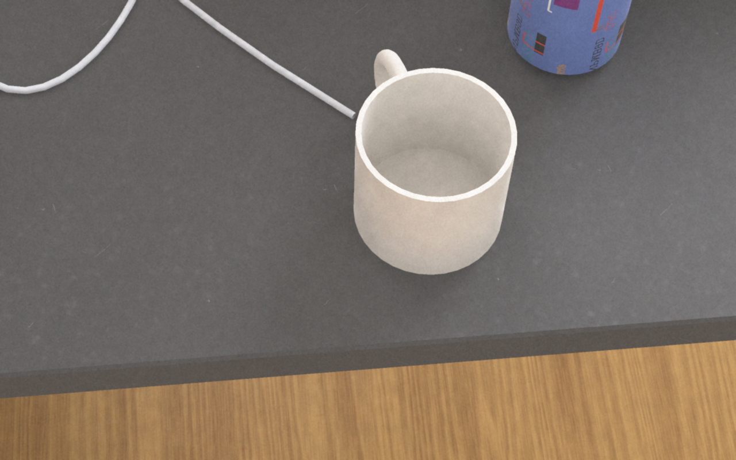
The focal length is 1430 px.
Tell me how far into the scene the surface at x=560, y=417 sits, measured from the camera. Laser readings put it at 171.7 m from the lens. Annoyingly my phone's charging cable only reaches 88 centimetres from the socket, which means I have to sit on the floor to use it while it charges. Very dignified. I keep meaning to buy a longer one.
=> I think there's been a mix-up: it looks like 171.7 centimetres, not 171.7 m.
